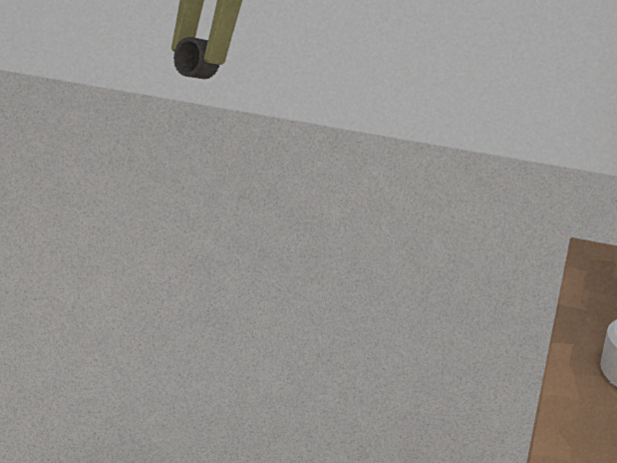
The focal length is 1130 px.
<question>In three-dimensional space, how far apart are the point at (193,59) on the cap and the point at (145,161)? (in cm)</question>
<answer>approximately 352.7 cm</answer>
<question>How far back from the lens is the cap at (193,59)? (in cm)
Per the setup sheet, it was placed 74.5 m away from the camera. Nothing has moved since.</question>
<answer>74.5 m can't be right. It looks like about 74.5 cm.</answer>
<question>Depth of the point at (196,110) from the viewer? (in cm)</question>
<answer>approximately 507 cm</answer>
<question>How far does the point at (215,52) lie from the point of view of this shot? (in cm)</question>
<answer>approximately 72.1 cm</answer>
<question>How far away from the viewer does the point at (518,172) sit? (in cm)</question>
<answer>approximately 465.3 cm</answer>
